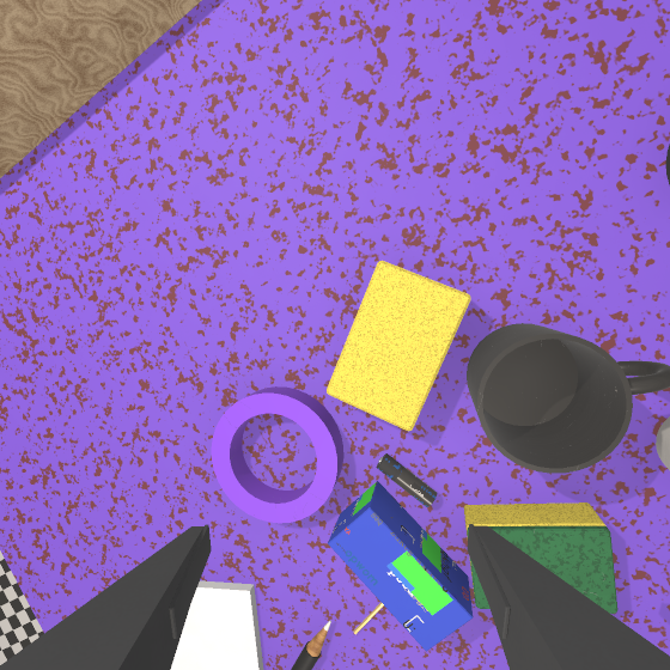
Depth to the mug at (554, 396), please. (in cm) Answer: 31.5 cm, roughly.
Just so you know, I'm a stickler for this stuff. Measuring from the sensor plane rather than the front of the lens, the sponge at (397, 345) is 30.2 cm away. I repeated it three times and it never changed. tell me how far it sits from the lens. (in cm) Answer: 30.2 cm from the camera.
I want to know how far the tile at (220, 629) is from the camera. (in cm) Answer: That's 39.3 cm.
